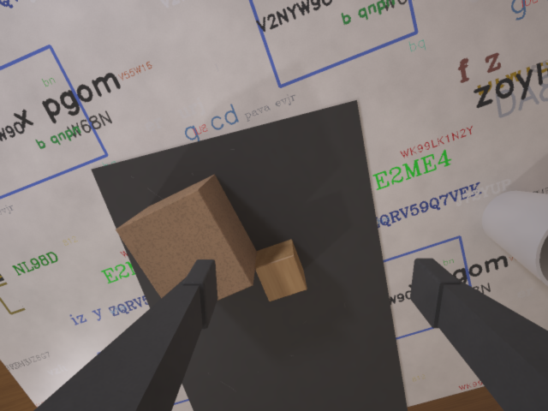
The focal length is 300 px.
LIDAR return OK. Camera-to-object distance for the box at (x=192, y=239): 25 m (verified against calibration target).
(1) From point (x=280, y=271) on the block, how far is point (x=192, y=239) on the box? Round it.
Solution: About 9 cm.
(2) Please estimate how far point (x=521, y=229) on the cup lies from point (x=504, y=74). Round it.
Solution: I'd say 14 cm.
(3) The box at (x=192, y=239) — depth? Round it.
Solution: I think there's been a mix-up: it looks like 25 cm, not 25 m.
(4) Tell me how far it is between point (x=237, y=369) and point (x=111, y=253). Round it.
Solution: Looks like 21 cm.
